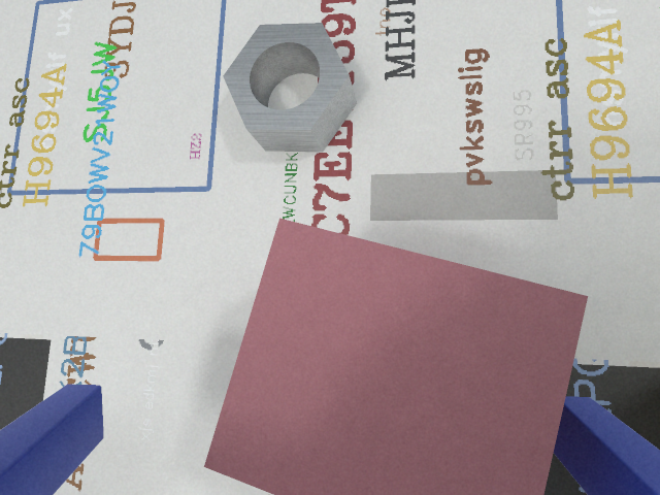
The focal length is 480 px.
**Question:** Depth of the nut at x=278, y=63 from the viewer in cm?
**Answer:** 14.4 cm from the camera.

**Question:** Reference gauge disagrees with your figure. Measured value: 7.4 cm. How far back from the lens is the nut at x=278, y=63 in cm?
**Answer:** 7.4 cm.

